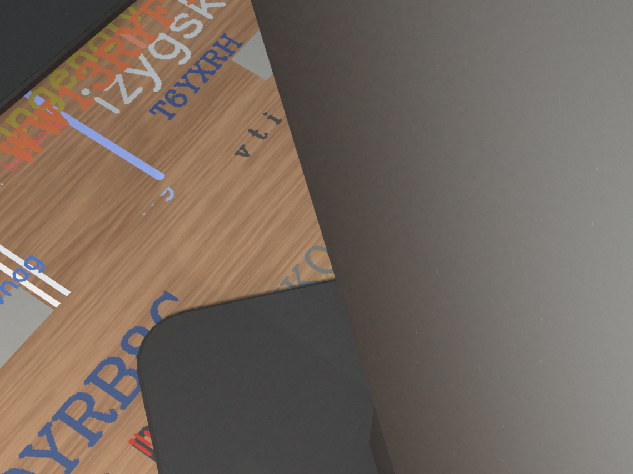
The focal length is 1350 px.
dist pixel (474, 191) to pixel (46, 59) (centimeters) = 42.8
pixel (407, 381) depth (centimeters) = 42.5
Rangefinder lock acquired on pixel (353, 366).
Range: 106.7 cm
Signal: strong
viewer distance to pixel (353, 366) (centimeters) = 106.7
